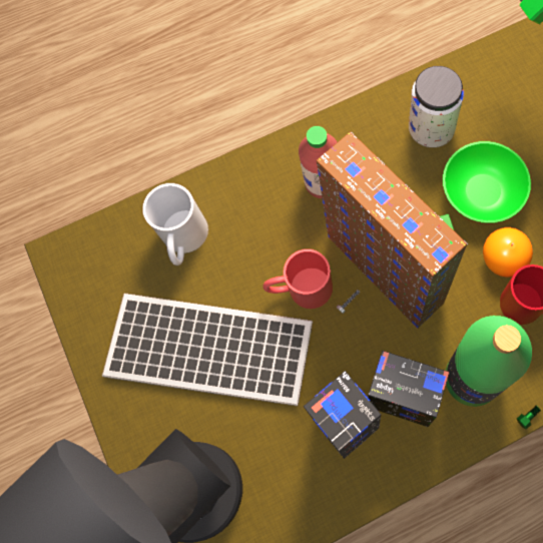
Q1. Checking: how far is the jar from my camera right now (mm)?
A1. 1176

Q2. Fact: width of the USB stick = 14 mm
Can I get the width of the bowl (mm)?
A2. 142

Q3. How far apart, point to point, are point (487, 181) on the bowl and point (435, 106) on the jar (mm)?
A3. 181

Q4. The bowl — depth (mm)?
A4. 1282

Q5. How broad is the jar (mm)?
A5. 77

